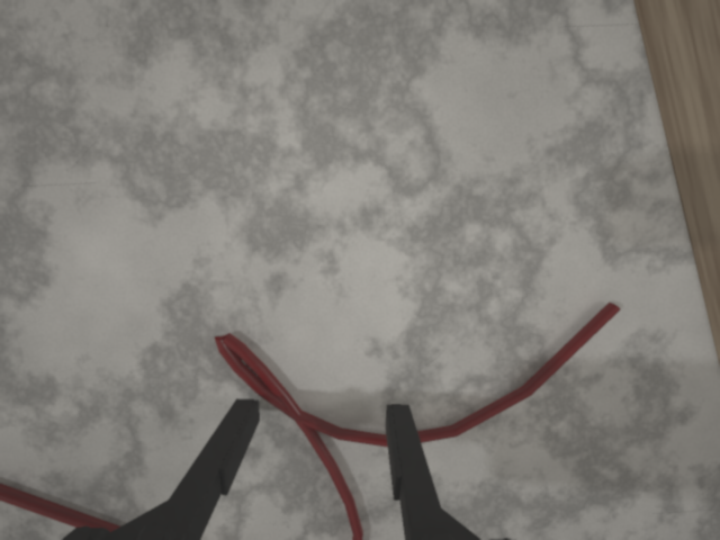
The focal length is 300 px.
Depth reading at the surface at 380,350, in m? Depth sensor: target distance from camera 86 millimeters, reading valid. 0.086 m
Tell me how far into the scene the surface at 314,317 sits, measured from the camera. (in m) 0.084 m
